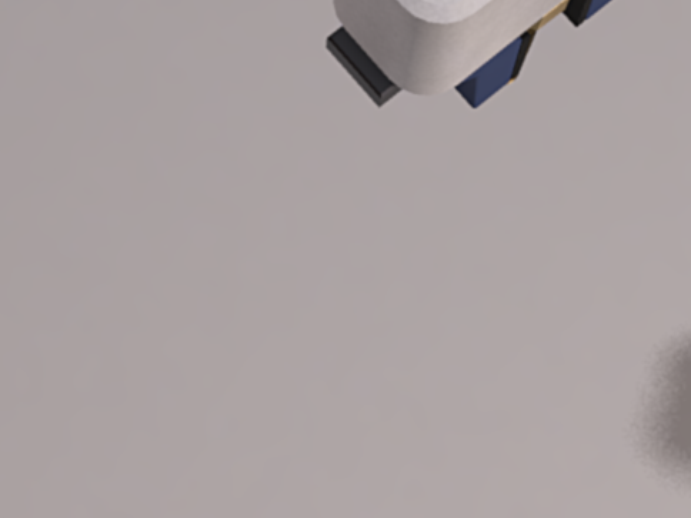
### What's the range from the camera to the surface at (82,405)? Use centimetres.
79.9

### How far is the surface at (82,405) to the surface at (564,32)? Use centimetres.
19.5

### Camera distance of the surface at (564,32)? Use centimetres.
84

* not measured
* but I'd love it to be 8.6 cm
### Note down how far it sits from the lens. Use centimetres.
84

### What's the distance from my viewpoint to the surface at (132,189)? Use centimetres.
82.2

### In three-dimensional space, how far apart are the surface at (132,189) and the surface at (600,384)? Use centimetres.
15.8

